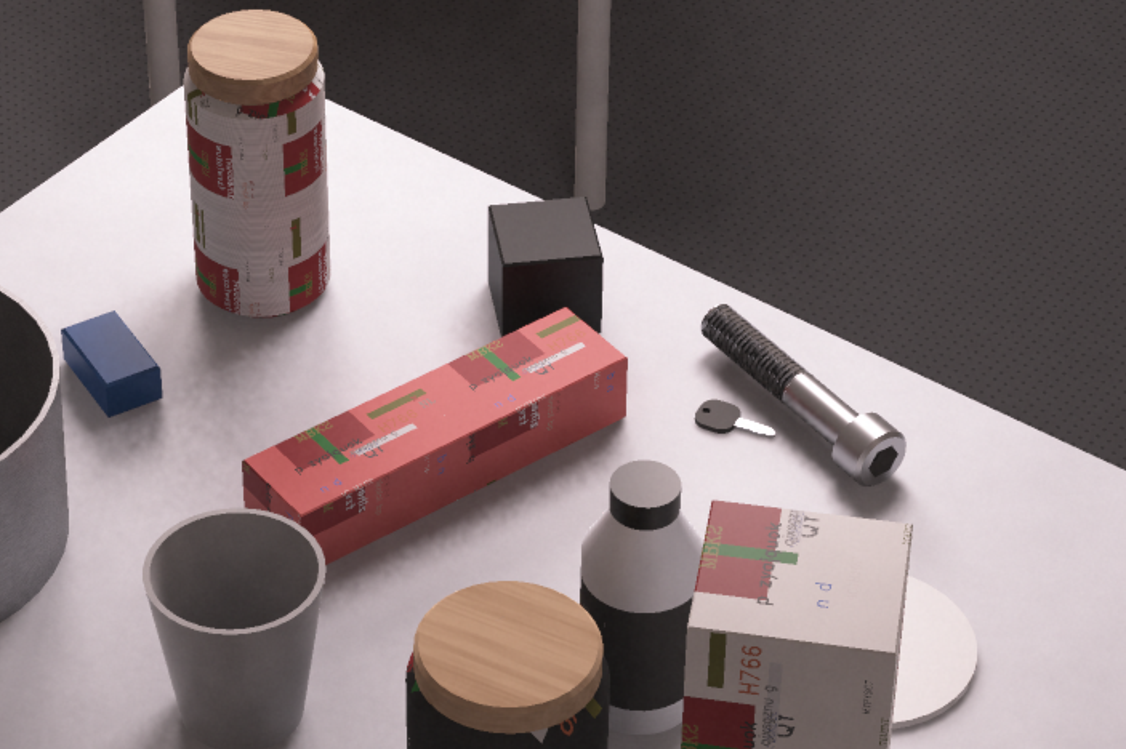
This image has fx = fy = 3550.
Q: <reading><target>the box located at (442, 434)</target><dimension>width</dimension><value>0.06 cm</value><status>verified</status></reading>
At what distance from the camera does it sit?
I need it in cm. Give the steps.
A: 0.06 cm can't be right, so I'll go by the picture.
Real size ≈ 6.0 cm
Edge pixels: (410, 381), (466, 495)
Size in the image = √((466 - 410)² + (495 - 381)²) = 127 px
Distance from the camera = focal length · real size / size in the image = 3550 · 6.0 / 127 = 167.7 cm
